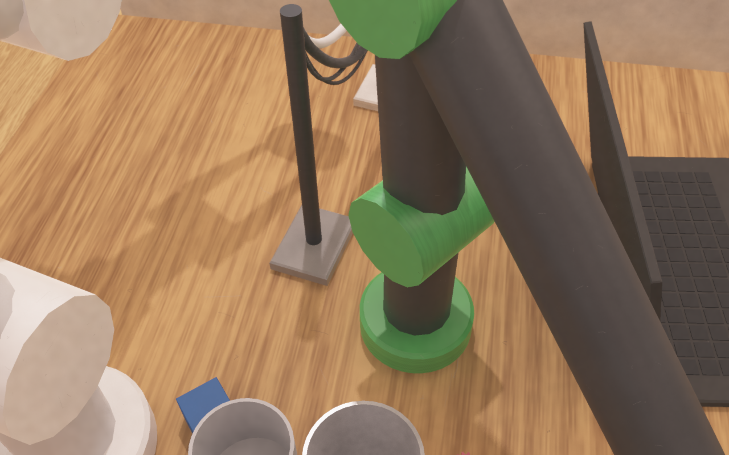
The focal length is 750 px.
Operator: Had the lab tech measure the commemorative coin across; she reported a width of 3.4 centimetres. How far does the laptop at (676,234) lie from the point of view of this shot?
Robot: 81 centimetres
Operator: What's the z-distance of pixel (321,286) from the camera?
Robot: 78.6 centimetres
